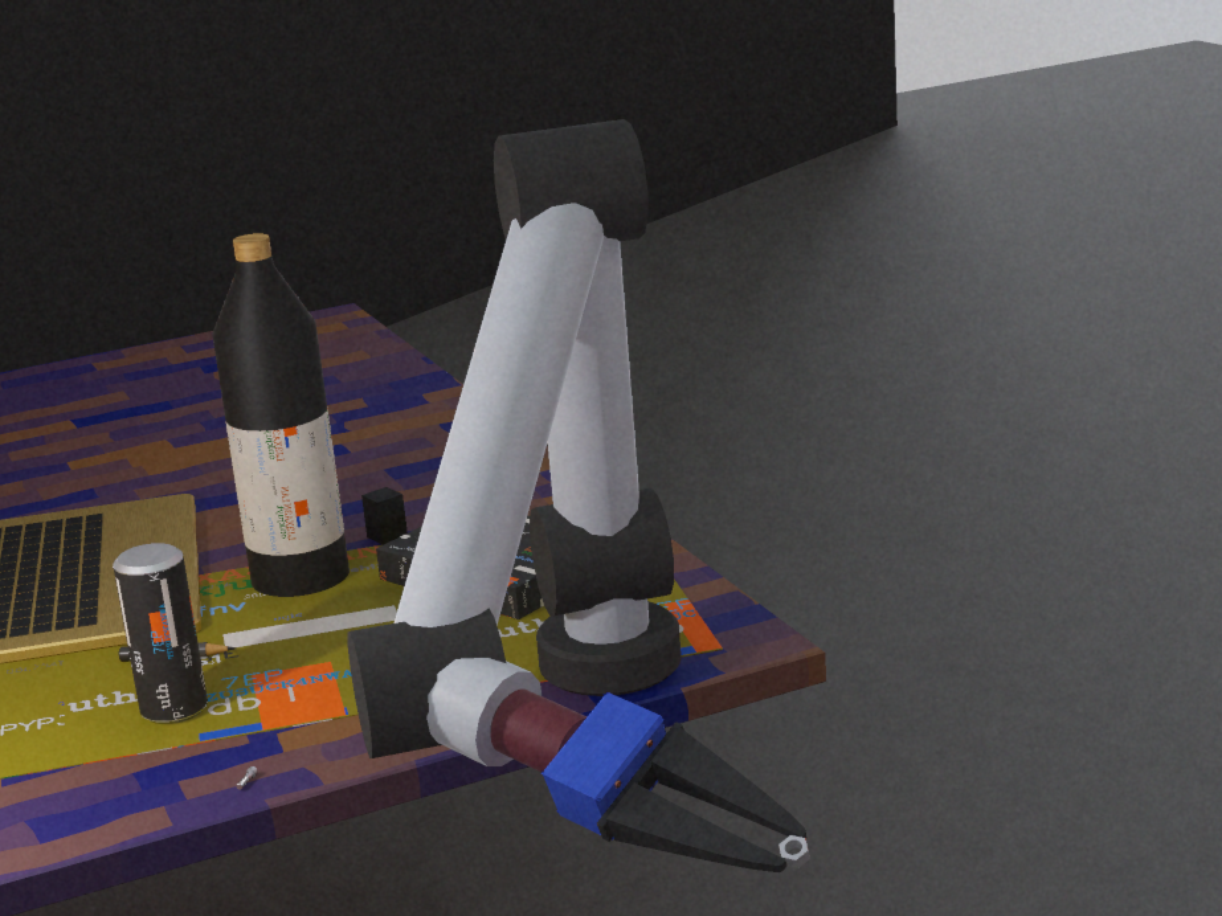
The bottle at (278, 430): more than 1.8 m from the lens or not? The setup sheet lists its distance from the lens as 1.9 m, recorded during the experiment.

Yes

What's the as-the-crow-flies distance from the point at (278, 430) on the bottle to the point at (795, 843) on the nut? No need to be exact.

0.8 m

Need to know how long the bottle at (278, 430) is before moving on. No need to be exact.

0.3 m

